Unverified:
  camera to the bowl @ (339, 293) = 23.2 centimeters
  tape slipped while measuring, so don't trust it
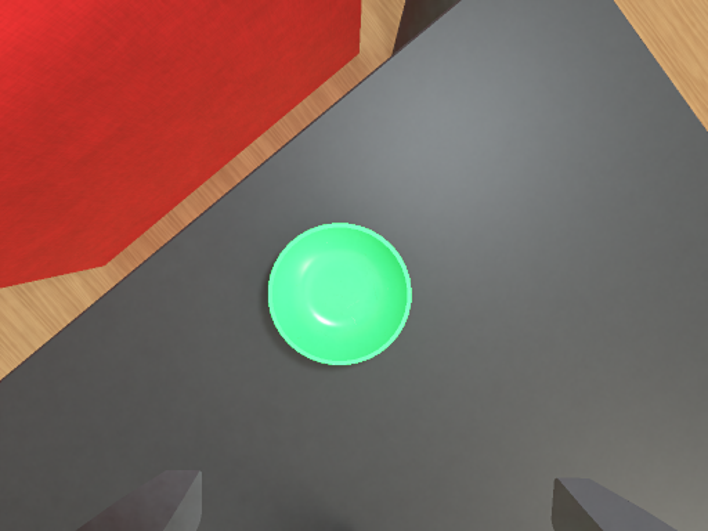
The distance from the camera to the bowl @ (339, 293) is 39.6 centimeters.
